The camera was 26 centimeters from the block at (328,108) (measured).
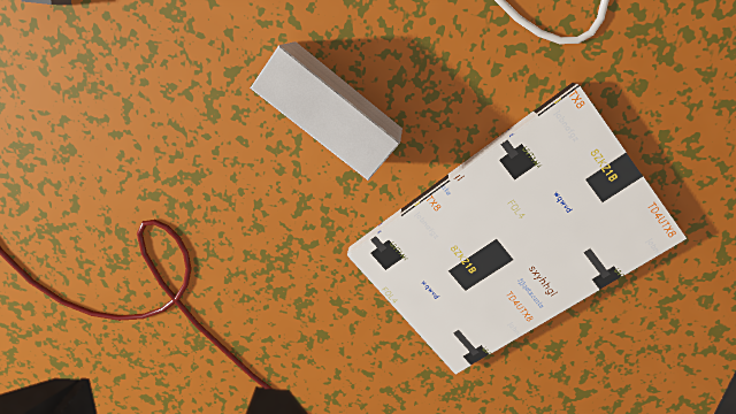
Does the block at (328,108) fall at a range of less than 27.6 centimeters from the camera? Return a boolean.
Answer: True
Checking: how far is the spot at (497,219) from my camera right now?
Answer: About 29.9 centimeters
